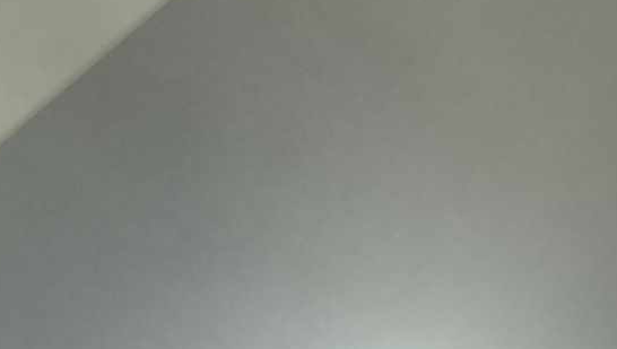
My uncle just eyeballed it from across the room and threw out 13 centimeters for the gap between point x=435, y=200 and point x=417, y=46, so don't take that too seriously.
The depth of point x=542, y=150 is 17 centimeters.
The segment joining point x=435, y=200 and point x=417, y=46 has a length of 3 centimeters.
